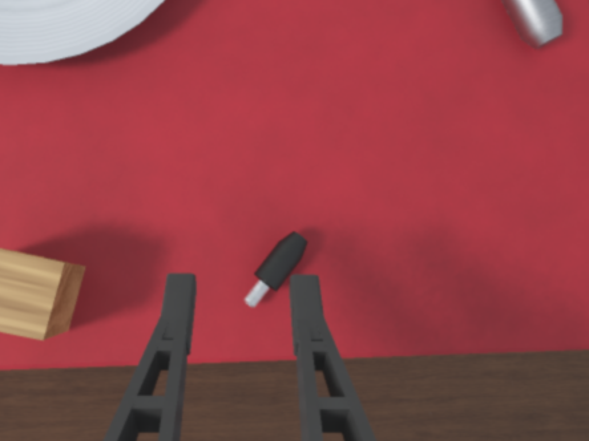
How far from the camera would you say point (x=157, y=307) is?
19.3 centimetres

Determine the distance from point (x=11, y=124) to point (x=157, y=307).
9.3 centimetres

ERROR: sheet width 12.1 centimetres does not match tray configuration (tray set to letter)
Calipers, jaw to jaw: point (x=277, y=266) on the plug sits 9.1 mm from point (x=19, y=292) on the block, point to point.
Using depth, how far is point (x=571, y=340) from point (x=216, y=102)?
18.7 centimetres

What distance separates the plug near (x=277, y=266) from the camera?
19.3 centimetres

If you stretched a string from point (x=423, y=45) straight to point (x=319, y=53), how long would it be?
4.9 centimetres

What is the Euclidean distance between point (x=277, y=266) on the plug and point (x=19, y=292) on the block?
That 9.1 mm doesn't fit this picture. I'd estimate 9.1 centimetres.

